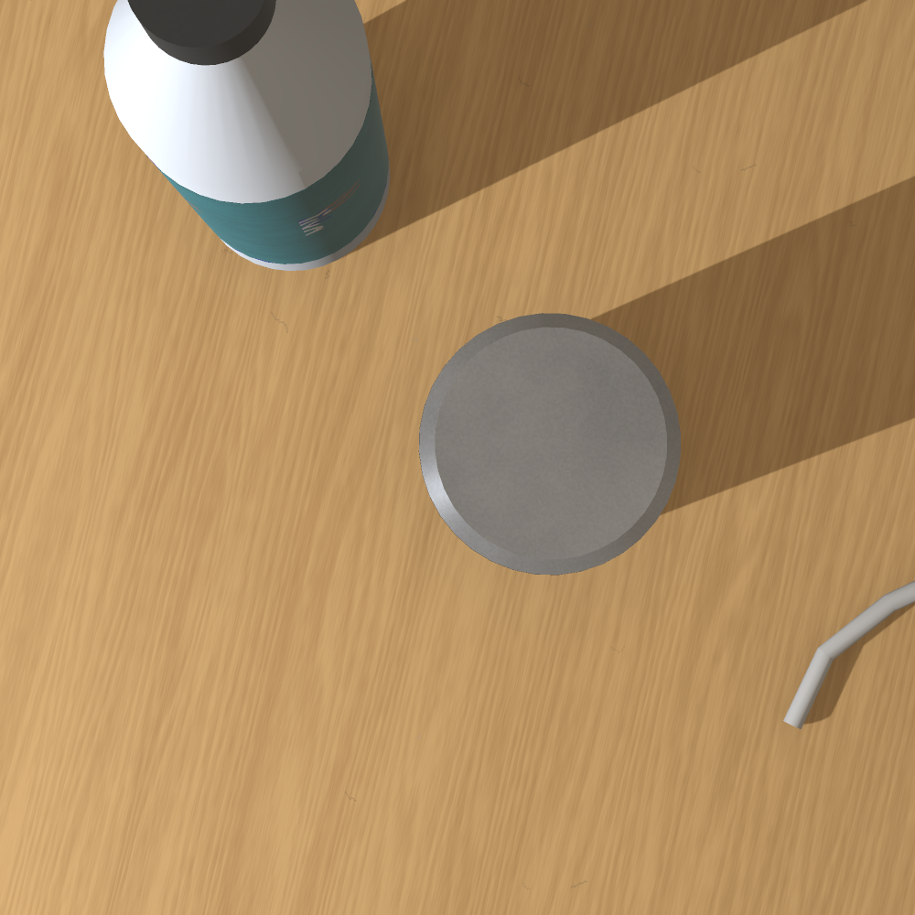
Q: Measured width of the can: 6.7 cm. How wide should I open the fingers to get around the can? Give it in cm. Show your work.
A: Real size = 6.7 cm (from the question)
Answer: 6.7 cm
